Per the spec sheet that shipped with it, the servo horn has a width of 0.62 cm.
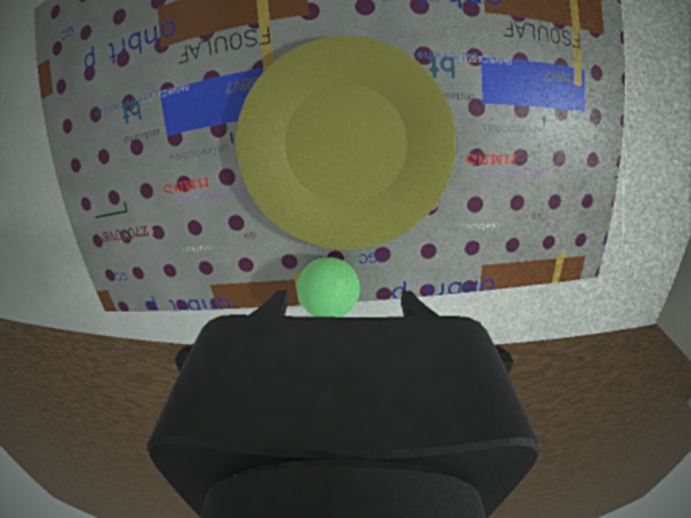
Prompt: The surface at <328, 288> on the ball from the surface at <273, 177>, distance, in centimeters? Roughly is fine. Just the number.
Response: 10

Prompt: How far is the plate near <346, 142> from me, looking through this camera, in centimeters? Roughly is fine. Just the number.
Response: 27

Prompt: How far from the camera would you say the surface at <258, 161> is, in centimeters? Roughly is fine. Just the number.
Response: 27

